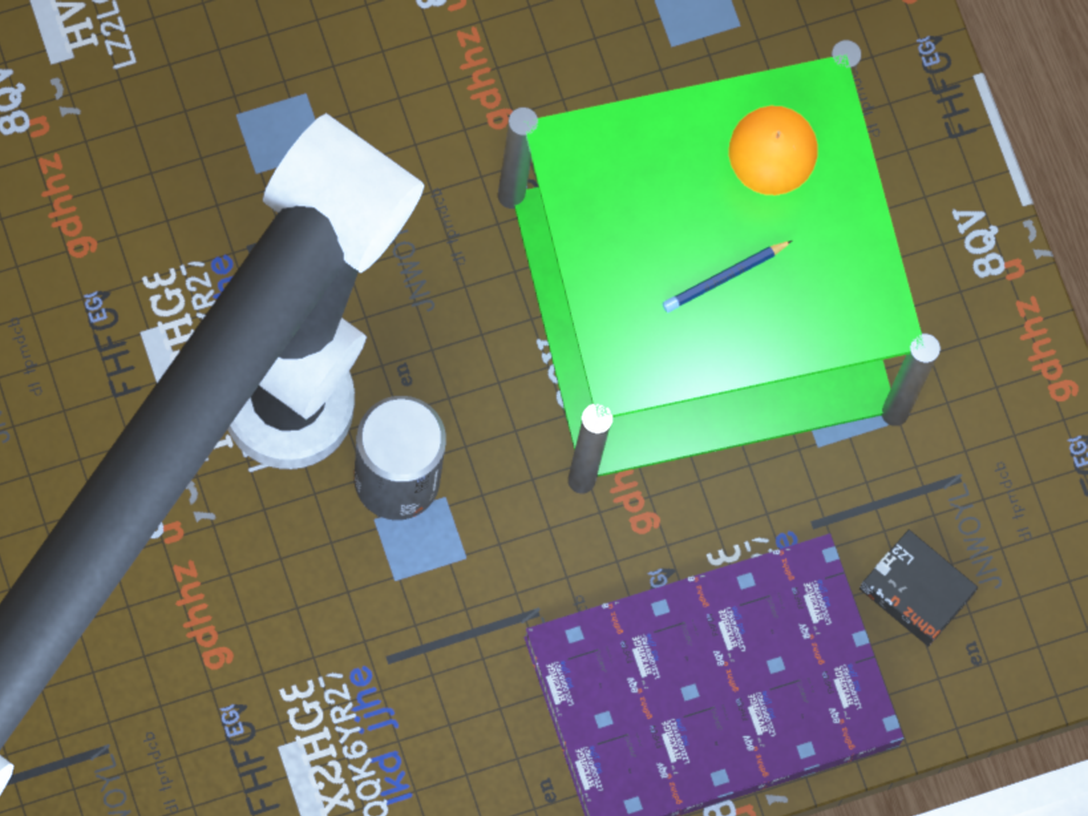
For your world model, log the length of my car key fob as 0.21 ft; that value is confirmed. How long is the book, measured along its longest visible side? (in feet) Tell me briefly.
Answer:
0.8 ft end to end.
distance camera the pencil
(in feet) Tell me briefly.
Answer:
Depth: 11.7 ft.
